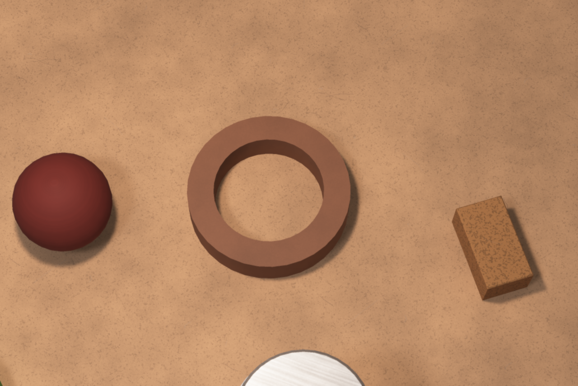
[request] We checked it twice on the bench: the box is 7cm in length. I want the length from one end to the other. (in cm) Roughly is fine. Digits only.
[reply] 7
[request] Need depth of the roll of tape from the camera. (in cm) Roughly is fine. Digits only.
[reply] 96
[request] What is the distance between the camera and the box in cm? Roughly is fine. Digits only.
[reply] 92
